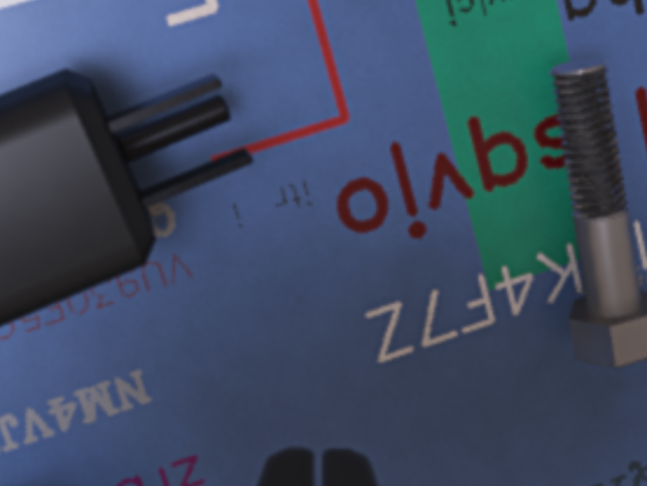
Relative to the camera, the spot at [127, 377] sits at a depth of 20.8cm.
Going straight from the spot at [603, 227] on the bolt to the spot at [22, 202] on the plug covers 9.9cm.
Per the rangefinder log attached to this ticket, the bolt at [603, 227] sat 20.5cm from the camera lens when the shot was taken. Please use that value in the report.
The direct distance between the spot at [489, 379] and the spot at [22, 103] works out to 10.2cm.
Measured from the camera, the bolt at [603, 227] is 20.5cm away.
